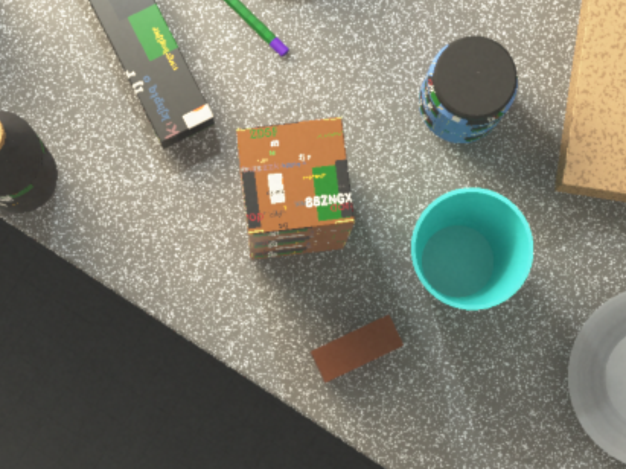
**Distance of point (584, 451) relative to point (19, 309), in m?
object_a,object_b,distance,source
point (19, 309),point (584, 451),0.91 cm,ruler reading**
I think there's been a mix-up: it looks like 0.91 m, not 0.91 cm.

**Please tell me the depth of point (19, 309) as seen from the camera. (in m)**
Approximately 2.32 m.

